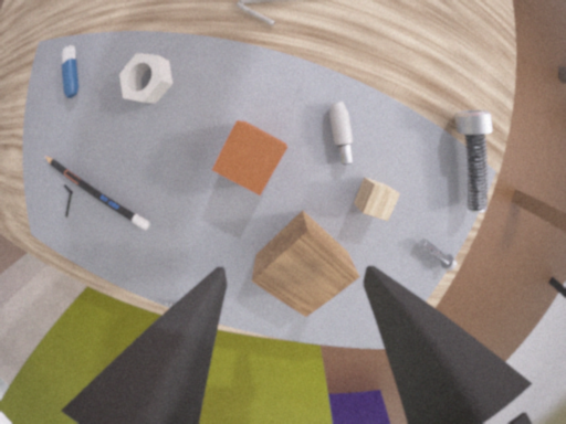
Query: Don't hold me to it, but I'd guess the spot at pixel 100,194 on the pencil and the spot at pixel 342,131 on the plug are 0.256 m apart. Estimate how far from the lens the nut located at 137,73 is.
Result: Approx. 0.115 m
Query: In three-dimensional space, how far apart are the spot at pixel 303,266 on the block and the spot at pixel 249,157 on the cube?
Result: Approx. 0.074 m
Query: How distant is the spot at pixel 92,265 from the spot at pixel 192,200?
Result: Approx. 0.159 m
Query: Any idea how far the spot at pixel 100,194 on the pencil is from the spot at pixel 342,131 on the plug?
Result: Approx. 0.195 m
